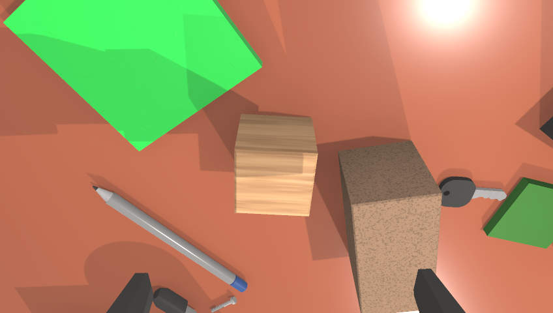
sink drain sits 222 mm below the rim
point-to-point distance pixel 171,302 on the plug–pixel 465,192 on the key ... 227 mm
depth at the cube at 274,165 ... 185 mm
